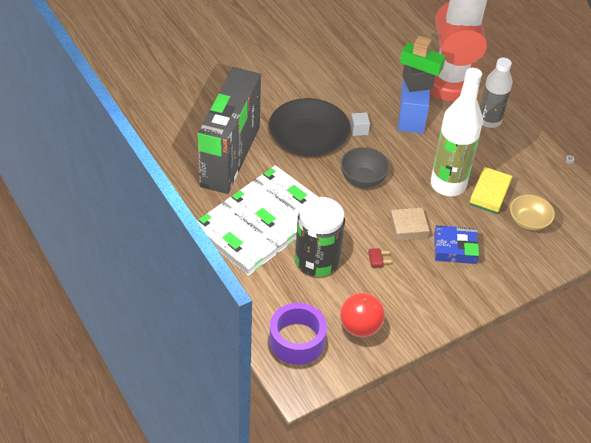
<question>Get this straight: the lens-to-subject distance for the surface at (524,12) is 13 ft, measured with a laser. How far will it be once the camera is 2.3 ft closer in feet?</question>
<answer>10.7 ft.</answer>
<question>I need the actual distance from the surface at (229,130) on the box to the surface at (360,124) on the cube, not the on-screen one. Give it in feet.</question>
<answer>About 1.2 ft.</answer>
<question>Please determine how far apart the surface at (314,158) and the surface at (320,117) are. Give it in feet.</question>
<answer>About 0.4 ft.</answer>
